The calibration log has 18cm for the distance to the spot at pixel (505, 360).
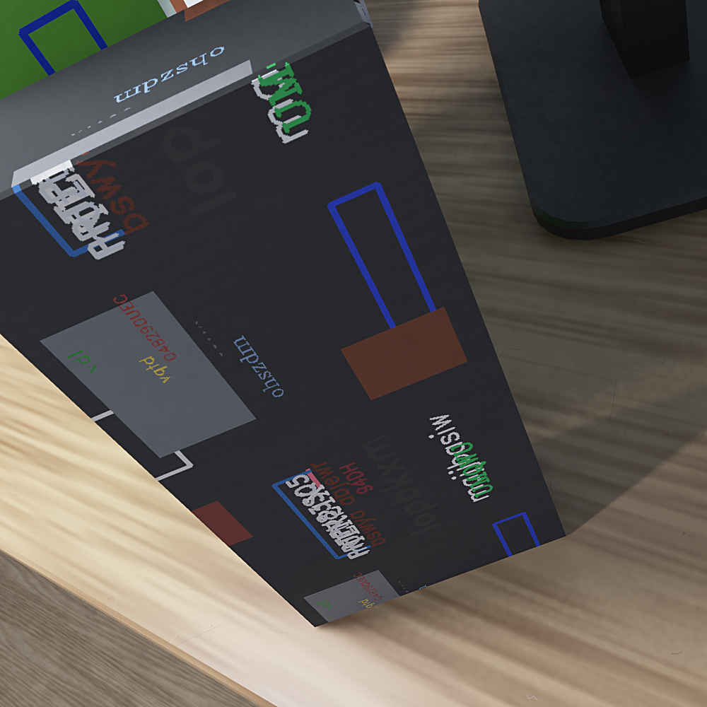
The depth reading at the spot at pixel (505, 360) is 18cm.
